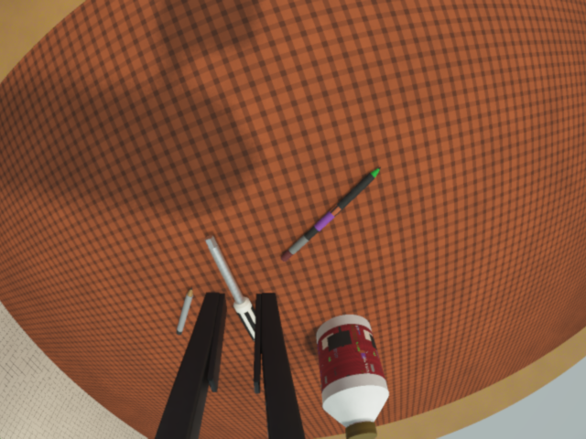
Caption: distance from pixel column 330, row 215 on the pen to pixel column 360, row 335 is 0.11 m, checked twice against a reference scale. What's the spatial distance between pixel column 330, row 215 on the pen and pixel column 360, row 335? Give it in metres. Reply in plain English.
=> I get 0.11 m.
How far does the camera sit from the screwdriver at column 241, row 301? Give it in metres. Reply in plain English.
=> Depth: 0.22 m.
